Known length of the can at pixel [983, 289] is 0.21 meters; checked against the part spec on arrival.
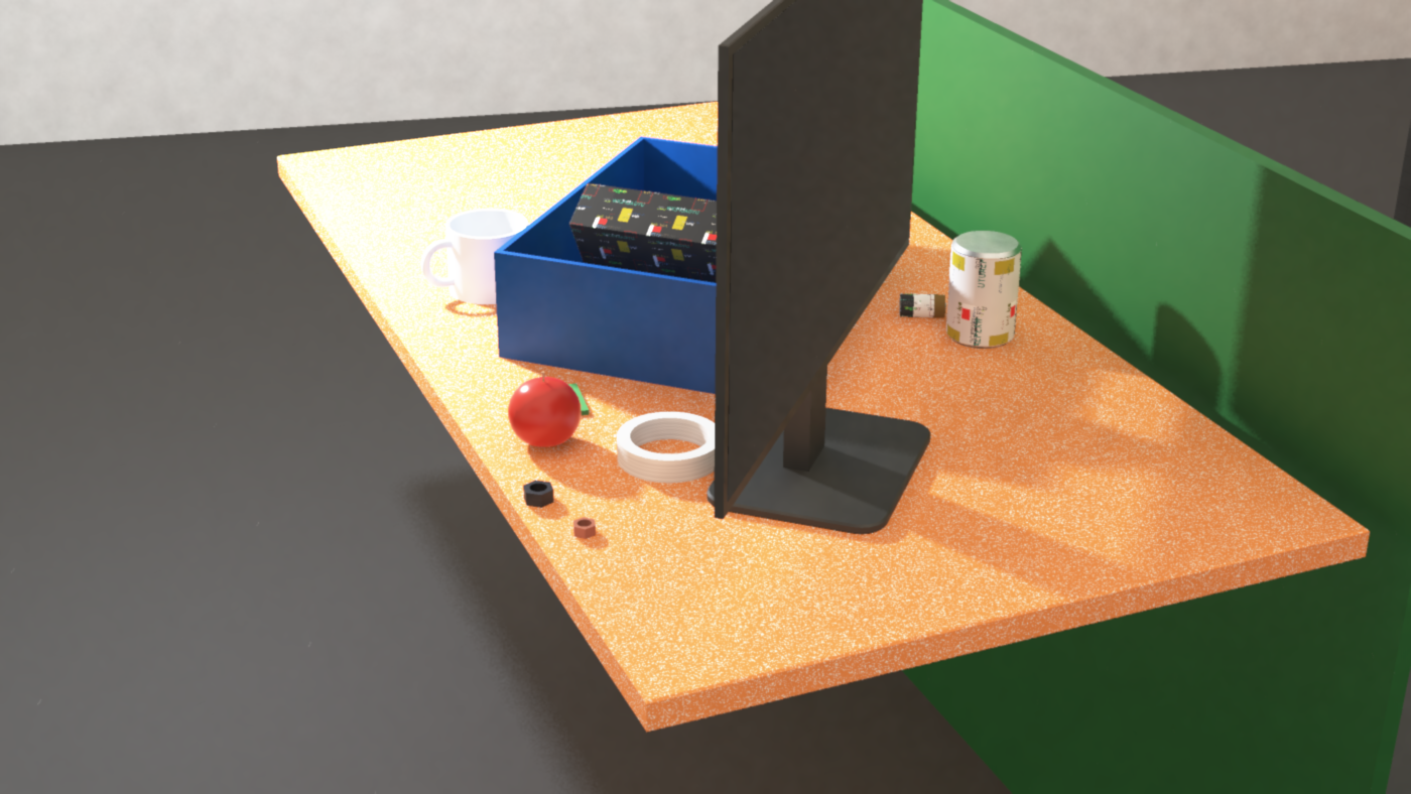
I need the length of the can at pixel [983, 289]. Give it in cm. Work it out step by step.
Physical size = 21.0 cm (from the question)
No estimate is needed, so the answer is 21.0 cm.
